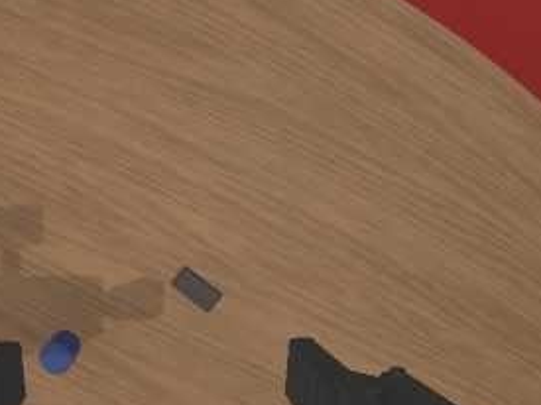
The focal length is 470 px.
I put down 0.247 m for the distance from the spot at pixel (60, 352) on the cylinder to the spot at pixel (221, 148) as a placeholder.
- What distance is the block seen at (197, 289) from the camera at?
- 0.366 m
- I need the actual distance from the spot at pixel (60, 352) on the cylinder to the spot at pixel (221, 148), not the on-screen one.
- 0.209 m
